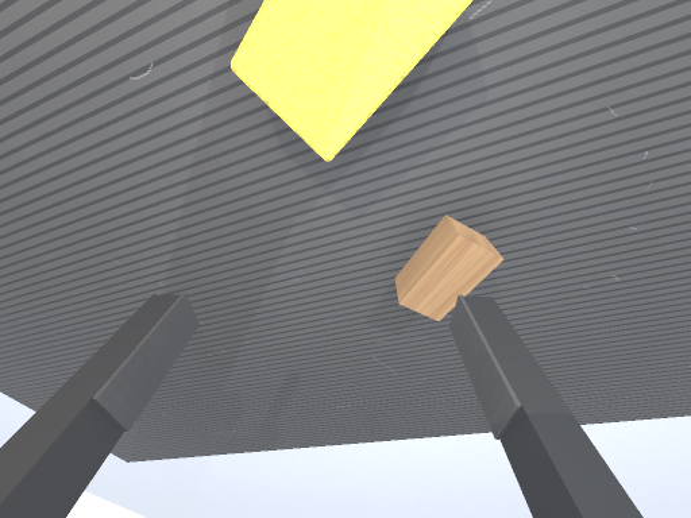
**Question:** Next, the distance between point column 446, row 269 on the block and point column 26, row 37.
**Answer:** 0.291 m

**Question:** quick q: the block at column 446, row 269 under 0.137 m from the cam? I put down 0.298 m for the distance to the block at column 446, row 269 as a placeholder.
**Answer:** no

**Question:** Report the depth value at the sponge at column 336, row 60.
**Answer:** 0.123 m

